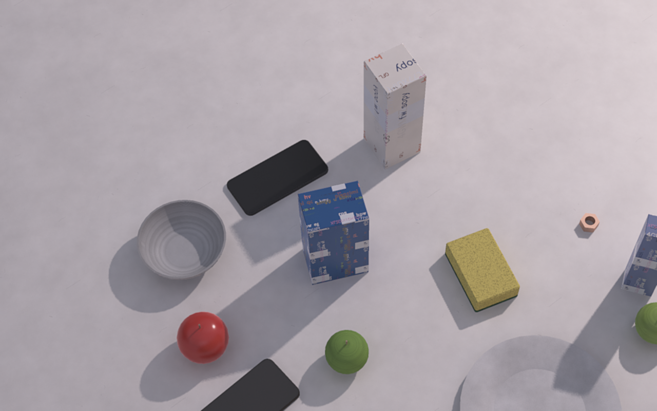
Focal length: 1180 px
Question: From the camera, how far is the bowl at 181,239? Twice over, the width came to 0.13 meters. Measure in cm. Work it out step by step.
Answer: Actual span: about 13.0 cm, as given
Opposite edges: (137, 239), (225, 239)
Span in the image = 225 - 137 = 88 px
Depth = focal length * actual span / span in the image = 1180 * 13.0 / 88 = 174.3 cm
